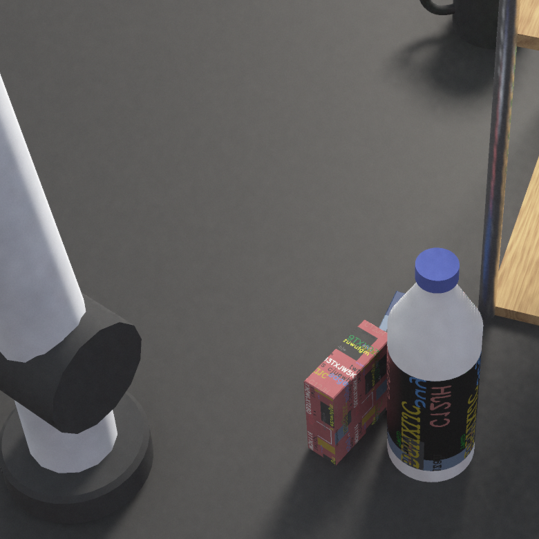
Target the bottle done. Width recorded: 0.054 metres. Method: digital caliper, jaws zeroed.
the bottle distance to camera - 0.865 metres
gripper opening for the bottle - 0.054 metres
